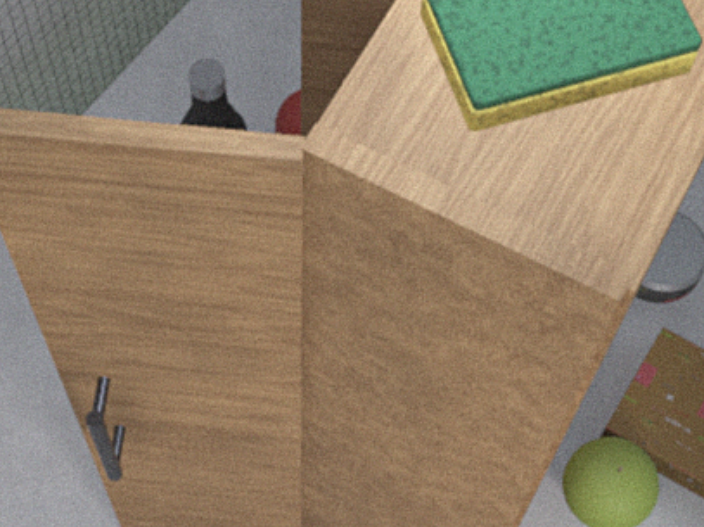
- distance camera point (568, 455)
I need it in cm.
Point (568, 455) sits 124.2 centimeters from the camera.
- 124.2 cm
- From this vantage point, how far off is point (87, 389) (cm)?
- 88.7 cm
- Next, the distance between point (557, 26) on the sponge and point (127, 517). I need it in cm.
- 65.7 cm
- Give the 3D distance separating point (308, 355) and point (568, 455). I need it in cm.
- 48.6 cm
